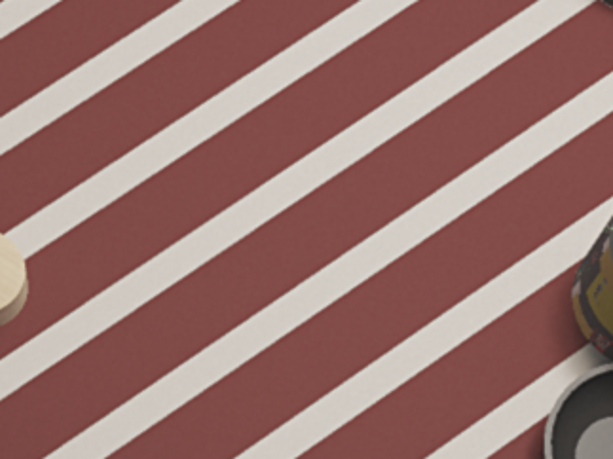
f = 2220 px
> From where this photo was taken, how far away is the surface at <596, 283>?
1068 millimetres
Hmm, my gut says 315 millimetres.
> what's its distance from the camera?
1068 millimetres
